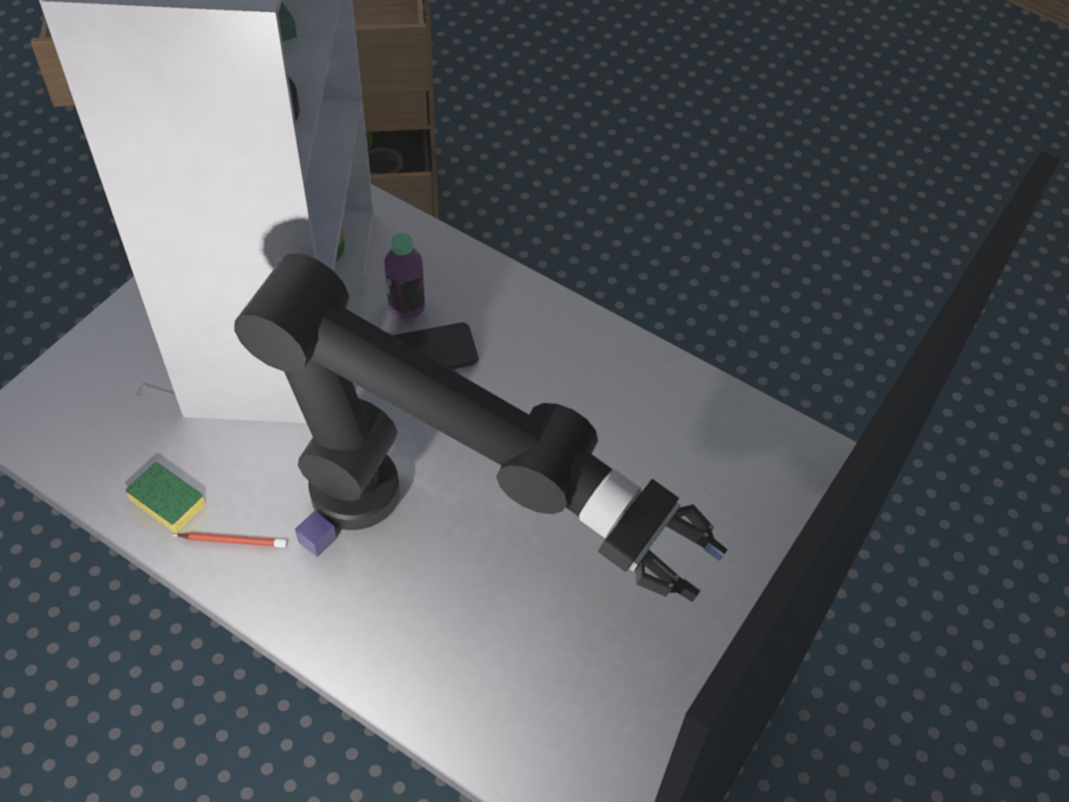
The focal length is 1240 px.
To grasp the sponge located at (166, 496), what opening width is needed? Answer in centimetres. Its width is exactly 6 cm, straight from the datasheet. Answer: 6
